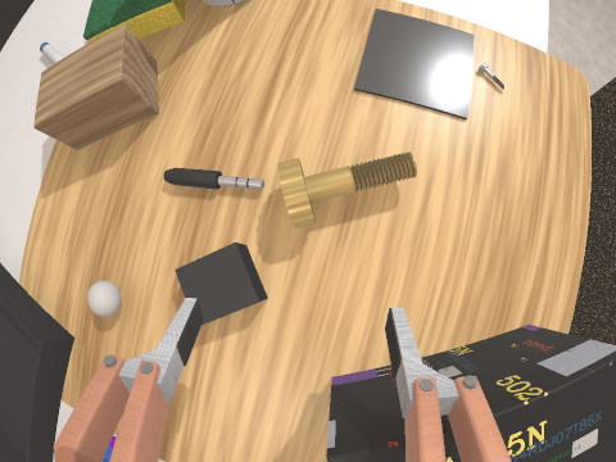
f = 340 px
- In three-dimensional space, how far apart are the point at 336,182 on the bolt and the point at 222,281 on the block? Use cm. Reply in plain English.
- About 8.4 centimeters, straight-line.
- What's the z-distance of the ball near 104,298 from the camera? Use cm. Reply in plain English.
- Looks like 19 centimeters.
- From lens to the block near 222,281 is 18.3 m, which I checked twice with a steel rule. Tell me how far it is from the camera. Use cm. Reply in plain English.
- I think there's been a mix-up: it looks like 18.3 centimeters, not 18.3 m.
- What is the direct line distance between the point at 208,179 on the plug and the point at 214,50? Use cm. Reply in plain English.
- About 11.1 centimeters.
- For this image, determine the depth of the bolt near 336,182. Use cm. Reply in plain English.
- Depth: 18 centimeters.
